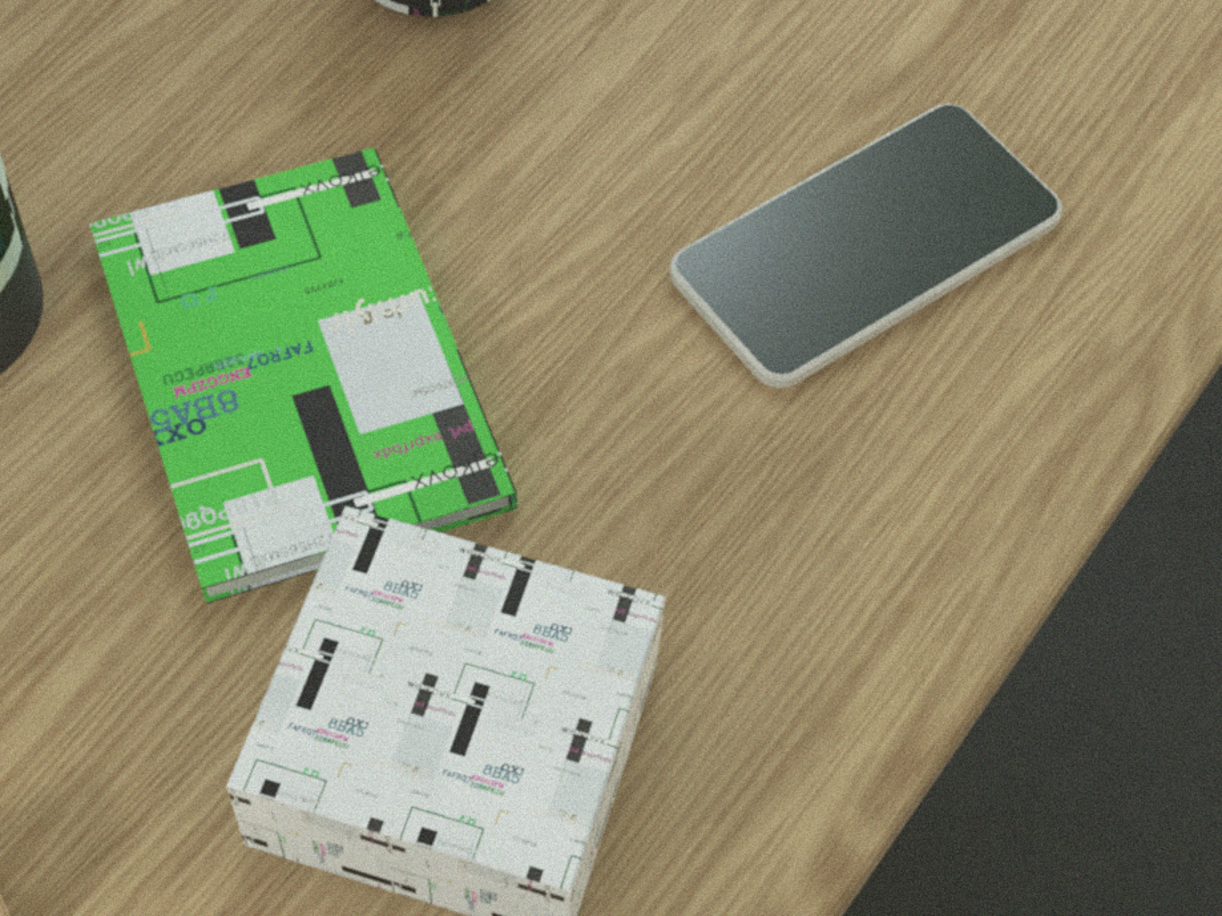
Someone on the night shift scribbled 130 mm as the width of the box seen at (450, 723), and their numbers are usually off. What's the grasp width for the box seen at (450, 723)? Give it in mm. 116
